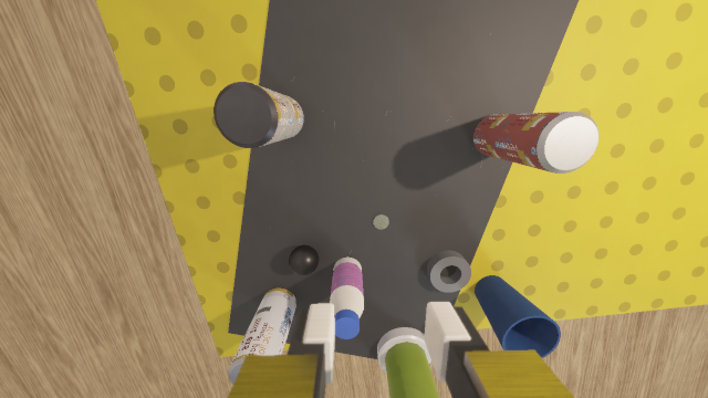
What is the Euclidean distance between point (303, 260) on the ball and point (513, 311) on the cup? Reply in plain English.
Measured in 3D, the distance from point (303, 260) on the ball to point (513, 311) on the cup is 277 mm.
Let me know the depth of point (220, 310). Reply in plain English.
The depth of point (220, 310) is 431 mm.
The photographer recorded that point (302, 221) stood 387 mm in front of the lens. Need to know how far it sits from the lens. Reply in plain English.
Measured from the camera, point (302, 221) is 387 mm away.
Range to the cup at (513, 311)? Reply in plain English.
In camera coordinates, the cup at (513, 311) has a depth of 334 mm.
